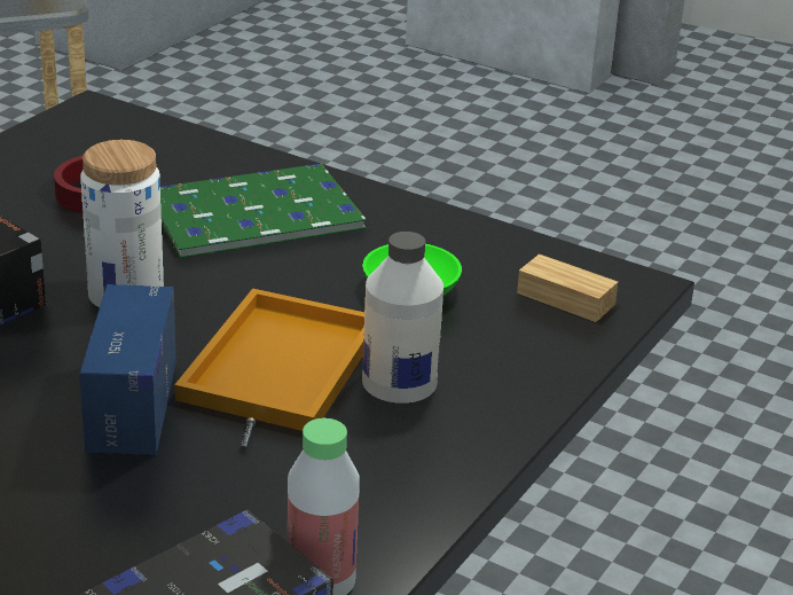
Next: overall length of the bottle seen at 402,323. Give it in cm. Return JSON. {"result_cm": 15}
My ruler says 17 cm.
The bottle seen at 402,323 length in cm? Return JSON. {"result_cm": 17}
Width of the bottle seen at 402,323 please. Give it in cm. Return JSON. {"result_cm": 7}
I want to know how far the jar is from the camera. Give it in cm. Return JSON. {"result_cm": 157}
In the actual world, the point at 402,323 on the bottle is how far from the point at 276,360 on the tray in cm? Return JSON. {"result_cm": 16}
